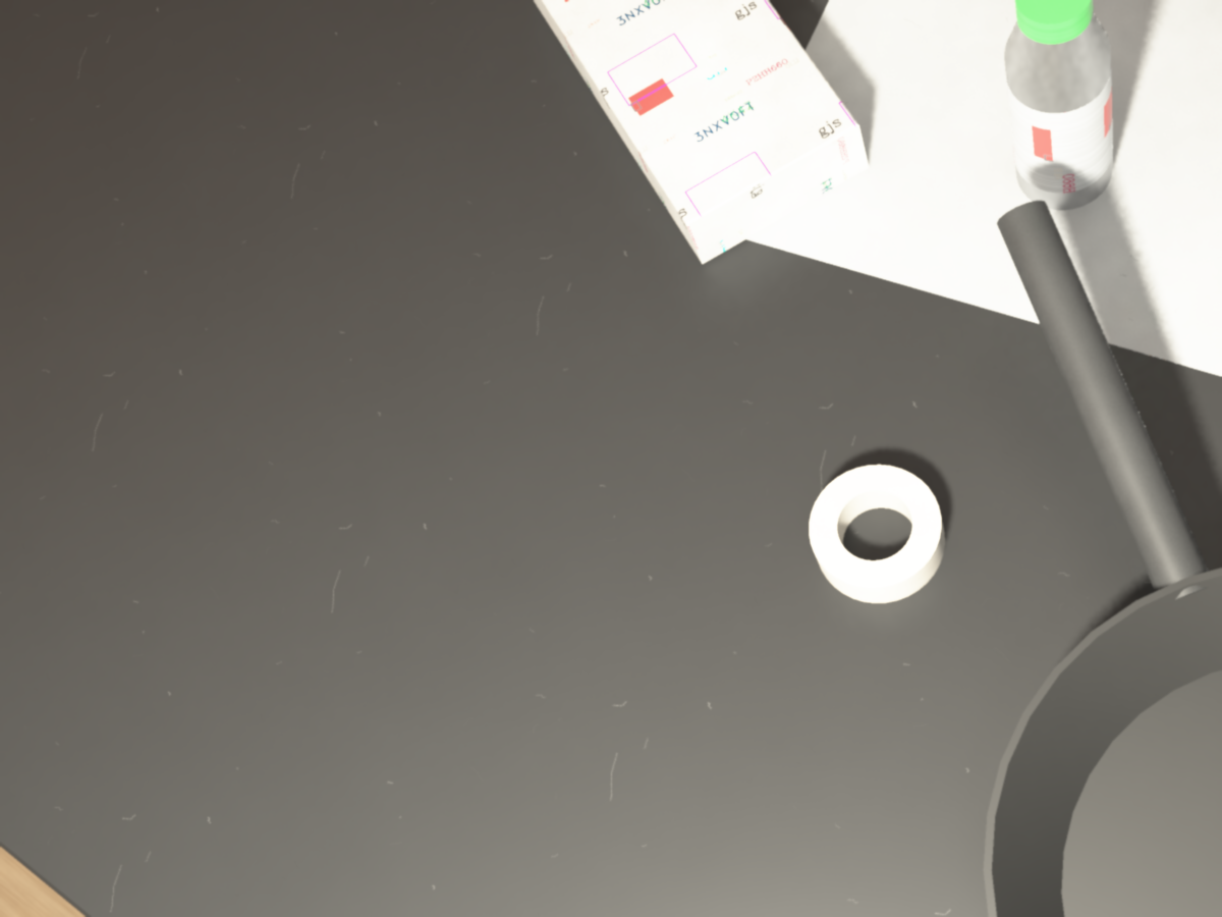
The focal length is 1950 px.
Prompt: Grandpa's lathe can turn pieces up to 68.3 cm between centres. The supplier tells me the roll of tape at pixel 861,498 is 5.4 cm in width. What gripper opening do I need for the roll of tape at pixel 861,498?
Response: 5.4 cm

